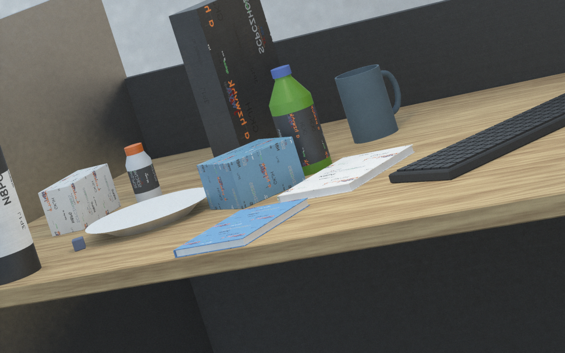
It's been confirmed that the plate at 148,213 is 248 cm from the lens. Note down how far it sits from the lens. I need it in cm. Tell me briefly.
The camera is 248 cm from the plate at 148,213.
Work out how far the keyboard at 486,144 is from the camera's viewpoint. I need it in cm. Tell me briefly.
That's 218 cm.
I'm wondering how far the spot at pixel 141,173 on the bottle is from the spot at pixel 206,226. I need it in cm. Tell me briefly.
32 cm
